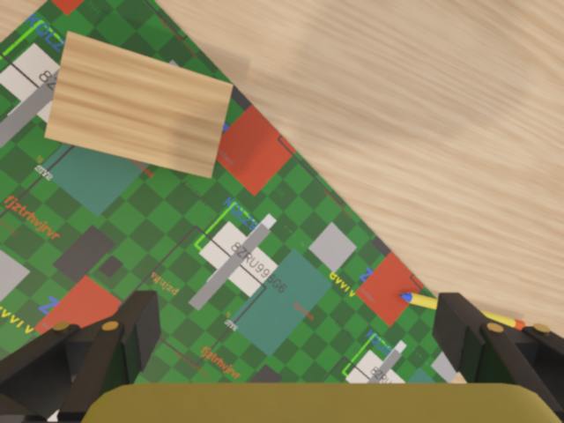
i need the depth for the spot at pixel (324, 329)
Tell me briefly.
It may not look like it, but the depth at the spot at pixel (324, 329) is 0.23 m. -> In camera coordinates, the spot at pixel (324, 329) has a depth of 0.23 m.
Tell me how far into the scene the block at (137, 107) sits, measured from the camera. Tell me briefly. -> The distance from the camera to the block at (137, 107) is 0.166 m.
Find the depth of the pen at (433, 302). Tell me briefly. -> The pen at (433, 302) has a depth from the camera of 0.242 m.
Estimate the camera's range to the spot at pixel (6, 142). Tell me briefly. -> The z-distance from the camera to the spot at pixel (6, 142) is 0.175 m.
